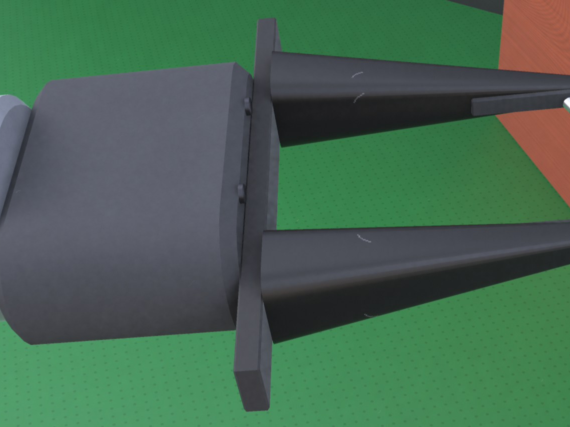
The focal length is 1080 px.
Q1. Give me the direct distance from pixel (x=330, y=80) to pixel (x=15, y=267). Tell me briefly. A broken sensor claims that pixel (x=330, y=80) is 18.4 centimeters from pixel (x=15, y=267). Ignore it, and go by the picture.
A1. The Euclidean distance from pixel (x=330, y=80) to pixel (x=15, y=267) measures 10.1 centimeters.

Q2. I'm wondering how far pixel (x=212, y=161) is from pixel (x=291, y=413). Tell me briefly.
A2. The 3D distance between pixel (x=291, y=413) and pixel (x=212, y=161) comes to 139.5 centimeters.

